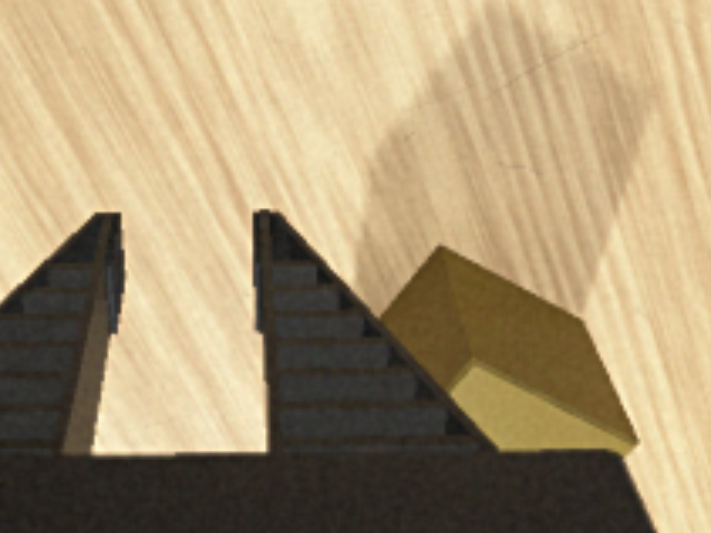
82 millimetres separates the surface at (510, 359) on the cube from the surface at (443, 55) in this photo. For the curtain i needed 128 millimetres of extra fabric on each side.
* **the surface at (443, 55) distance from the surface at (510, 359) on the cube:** 82 millimetres
